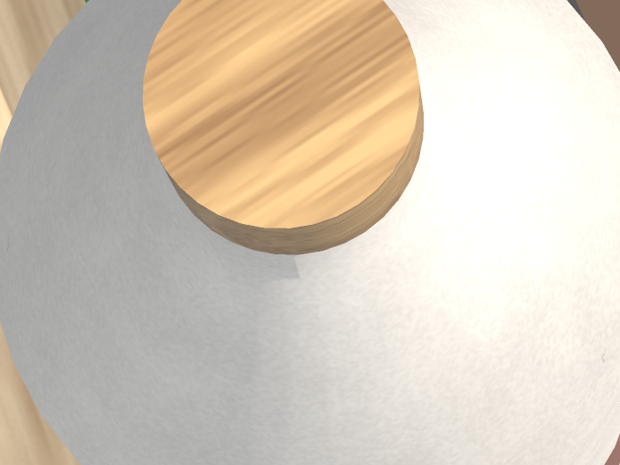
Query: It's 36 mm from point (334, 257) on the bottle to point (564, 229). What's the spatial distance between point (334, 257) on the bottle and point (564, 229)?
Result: 36 mm
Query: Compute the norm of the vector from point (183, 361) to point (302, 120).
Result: 42 mm
